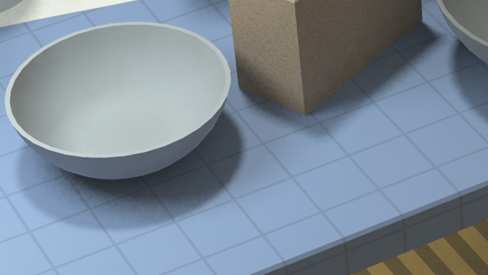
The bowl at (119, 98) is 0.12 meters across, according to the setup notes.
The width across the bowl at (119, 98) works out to 0.12 meters.
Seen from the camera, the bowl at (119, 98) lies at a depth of 1.3 meters.
